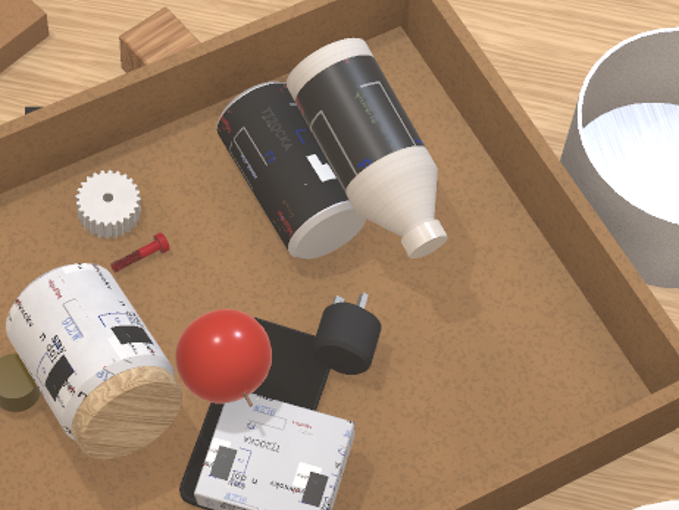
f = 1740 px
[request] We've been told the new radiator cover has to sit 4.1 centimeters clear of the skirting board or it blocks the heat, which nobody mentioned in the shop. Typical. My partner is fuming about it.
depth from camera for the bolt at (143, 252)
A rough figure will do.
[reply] I'd estimate 126 centimeters.
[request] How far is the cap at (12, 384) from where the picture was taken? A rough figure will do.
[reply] Looks like 119 centimeters.
